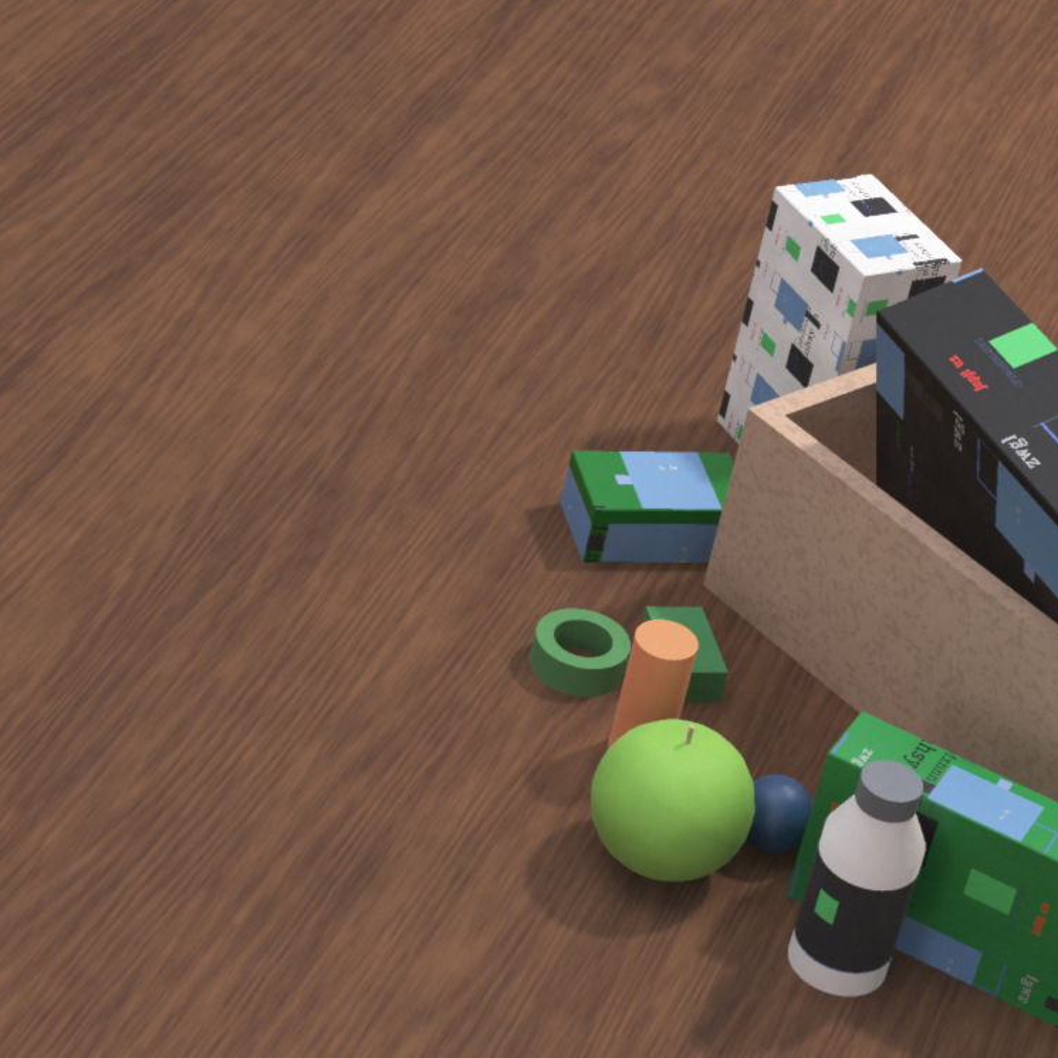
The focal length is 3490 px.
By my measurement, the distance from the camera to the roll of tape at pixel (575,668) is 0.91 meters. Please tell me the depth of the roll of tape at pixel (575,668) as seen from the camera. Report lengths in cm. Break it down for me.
Depth ≈ 91.0 cm (your figure)
No estimate is needed, so the answer is 91.0 cm.
